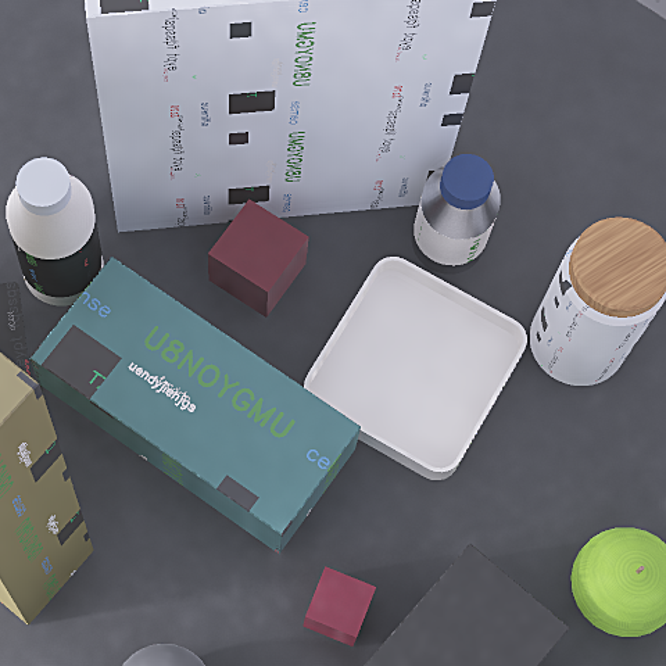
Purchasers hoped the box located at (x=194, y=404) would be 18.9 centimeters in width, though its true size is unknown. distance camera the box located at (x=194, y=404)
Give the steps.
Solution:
Physical size ≈ 8.9 cm
Edge pixels: (150, 463), (236, 341)
Size in pixels = √((236 − 150)² + (463 − 341)²) = 149 px
Focal length ≈ 1710 px
Depth = focal length × physical size / size in pixels = 1710 × 8.9 / 149 = 102.1 cm
